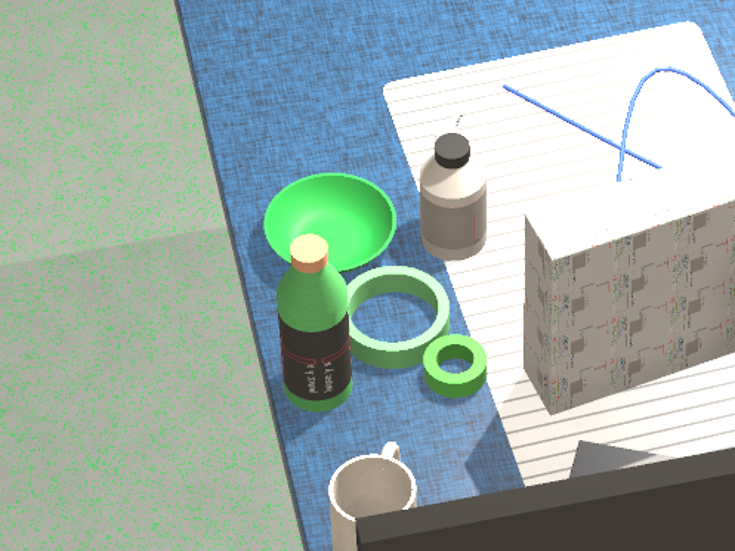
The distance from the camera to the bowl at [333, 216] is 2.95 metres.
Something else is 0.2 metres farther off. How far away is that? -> That would be 3.15 metres.
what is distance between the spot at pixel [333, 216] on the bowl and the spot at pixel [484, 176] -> It comes to 0.16 metres.
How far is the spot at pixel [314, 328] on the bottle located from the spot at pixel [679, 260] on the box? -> 0.3 metres
